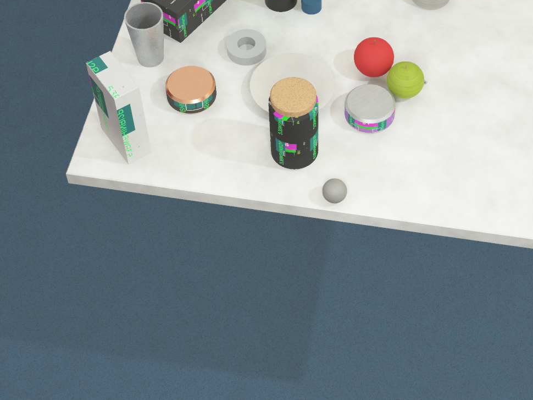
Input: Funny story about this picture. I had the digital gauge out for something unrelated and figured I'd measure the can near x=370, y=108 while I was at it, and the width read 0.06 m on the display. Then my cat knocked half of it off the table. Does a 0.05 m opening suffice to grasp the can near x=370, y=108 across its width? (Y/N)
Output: N.
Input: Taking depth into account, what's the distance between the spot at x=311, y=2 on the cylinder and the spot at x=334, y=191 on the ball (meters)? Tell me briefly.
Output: 0.31 m
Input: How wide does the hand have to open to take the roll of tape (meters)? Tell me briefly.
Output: 0.05 m wide.
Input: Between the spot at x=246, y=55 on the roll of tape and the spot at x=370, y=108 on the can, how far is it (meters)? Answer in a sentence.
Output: I get 0.18 m.
